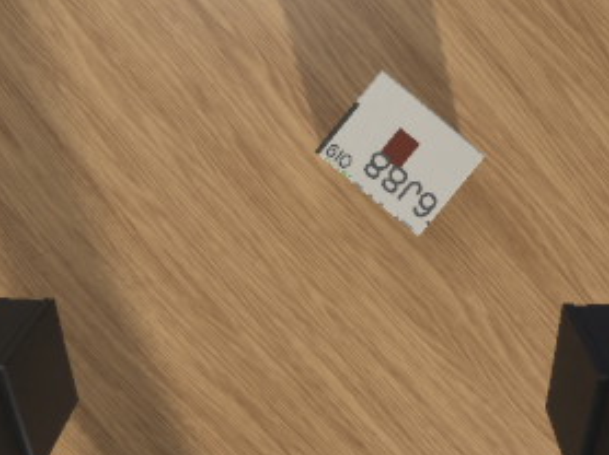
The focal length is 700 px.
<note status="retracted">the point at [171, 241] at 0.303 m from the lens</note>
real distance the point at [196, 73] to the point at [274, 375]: 0.185 m.
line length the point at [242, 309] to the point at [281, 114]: 0.117 m.
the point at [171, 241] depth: 0.408 m.
